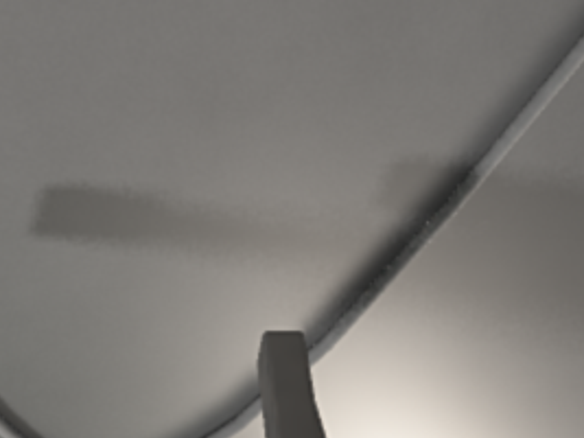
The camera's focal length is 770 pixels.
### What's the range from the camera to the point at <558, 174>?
The z-distance from the camera to the point at <558, 174> is 6.7 inches.

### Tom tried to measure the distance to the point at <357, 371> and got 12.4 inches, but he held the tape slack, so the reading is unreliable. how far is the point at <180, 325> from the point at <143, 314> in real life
The straight-line distance between the point at <143, 314> and the point at <180, 325> is 0.3 inches.

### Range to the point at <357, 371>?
Along the camera's viewing axis, the point at <357, 371> is 7.2 inches out.

